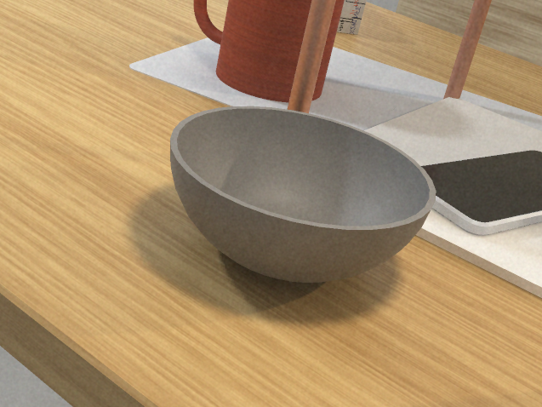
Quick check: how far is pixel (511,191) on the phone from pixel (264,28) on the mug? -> about 7.8 in
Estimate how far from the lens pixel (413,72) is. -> about 28.2 in
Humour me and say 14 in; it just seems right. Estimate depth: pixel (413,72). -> about 28.2 in
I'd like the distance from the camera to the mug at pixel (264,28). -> about 21.9 in
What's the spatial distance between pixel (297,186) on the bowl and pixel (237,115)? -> about 1.9 in
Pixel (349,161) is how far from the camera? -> about 16.9 in
